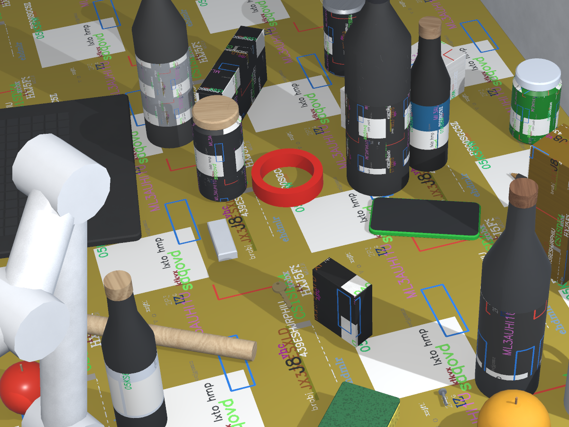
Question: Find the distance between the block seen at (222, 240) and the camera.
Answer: 183 cm.

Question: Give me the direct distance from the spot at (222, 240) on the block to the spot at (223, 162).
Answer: Straight line: 11 cm.

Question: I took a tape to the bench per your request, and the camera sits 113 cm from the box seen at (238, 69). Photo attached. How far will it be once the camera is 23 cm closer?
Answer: That comes to 90 cm.

